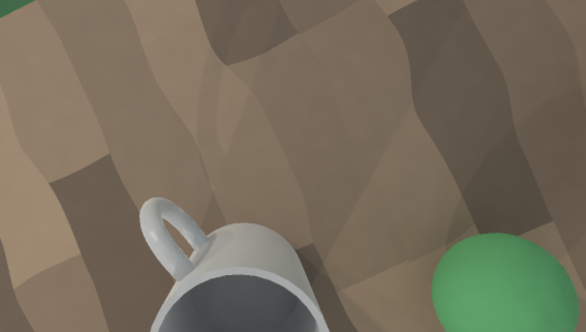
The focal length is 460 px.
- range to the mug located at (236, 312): 28 cm.
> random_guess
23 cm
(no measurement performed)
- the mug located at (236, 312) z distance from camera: 28 cm.
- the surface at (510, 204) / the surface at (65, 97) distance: 28 cm.
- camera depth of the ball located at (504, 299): 23 cm.
